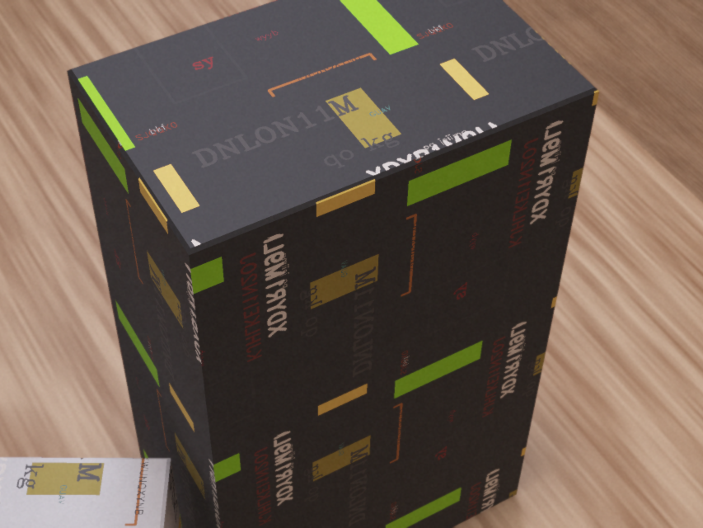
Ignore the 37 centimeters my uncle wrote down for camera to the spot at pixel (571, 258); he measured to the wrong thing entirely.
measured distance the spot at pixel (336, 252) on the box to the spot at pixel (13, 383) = 19.6 centimeters
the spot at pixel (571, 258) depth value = 46.9 centimeters
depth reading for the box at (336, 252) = 27.1 centimeters
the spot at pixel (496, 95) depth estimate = 27.8 centimeters
